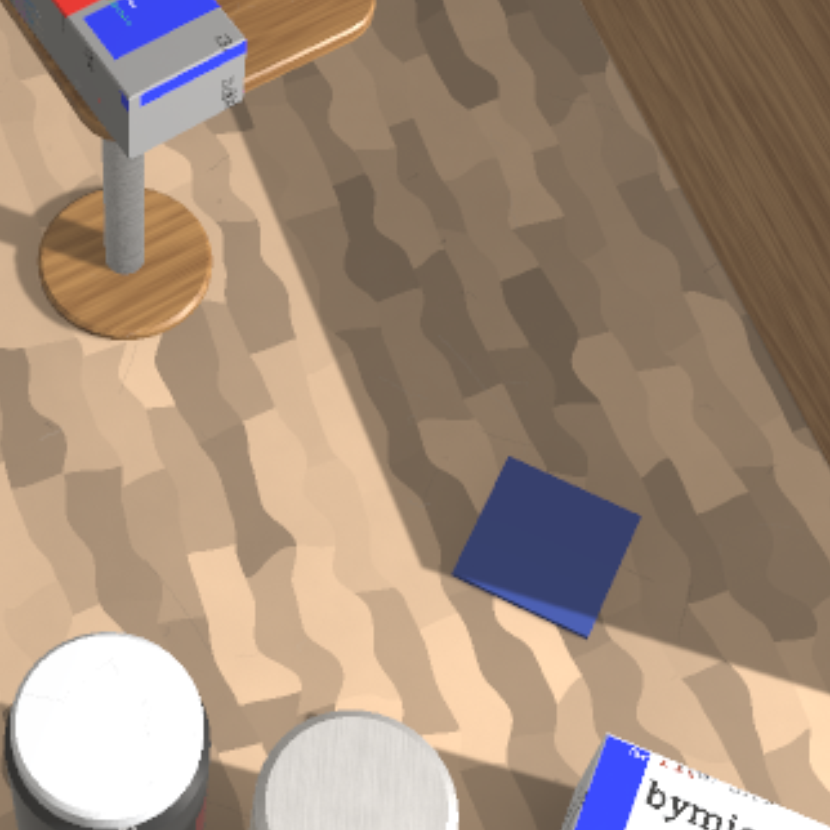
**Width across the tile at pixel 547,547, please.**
Approx. 6.1 cm

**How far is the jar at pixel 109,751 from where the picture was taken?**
Approx. 76.5 cm

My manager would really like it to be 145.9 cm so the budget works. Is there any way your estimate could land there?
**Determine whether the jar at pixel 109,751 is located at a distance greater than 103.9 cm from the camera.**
No

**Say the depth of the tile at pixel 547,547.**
Approx. 95.2 cm

